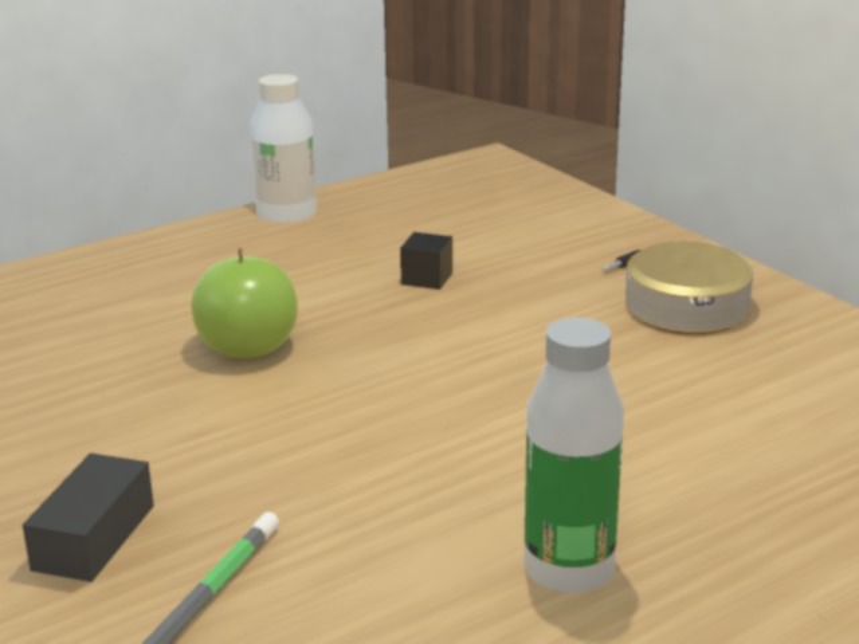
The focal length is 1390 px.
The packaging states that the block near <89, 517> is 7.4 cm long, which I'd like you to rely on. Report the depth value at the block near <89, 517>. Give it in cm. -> 68.2 cm
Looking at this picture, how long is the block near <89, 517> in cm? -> 7.4 cm
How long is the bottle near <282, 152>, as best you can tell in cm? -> 11.3 cm
